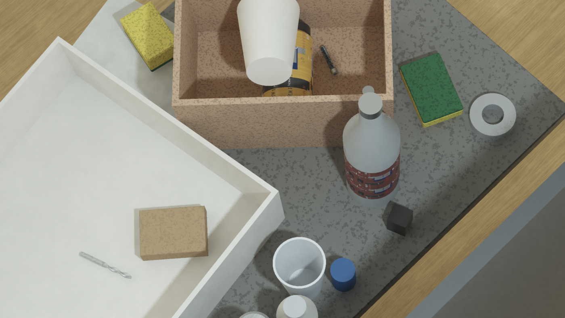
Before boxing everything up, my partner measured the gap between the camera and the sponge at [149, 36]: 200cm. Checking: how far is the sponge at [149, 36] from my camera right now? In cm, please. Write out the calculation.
Distance from the camera = 200.0 cm (your figure)
No estimate is needed, so the answer is 200.0 cm.
